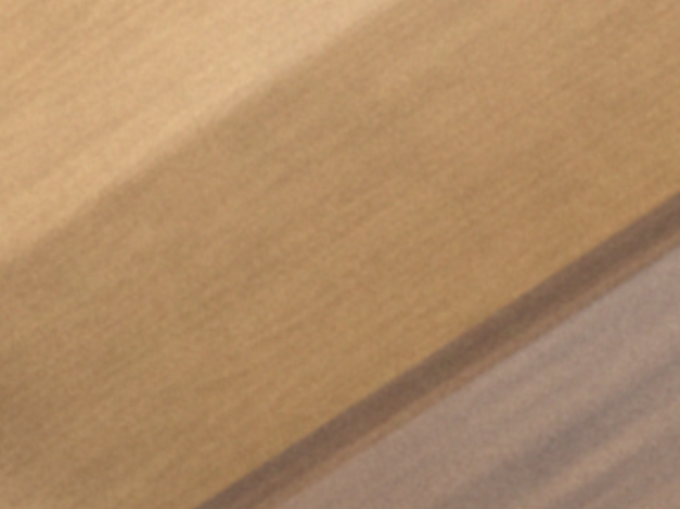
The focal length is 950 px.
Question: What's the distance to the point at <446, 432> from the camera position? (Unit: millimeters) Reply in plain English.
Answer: Approximately 178 millimetres.

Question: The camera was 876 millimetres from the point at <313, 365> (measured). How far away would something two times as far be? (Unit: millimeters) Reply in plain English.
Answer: It works out to 1752 millimetres.

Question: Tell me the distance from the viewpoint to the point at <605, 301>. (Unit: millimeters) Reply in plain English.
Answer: 180 millimetres.

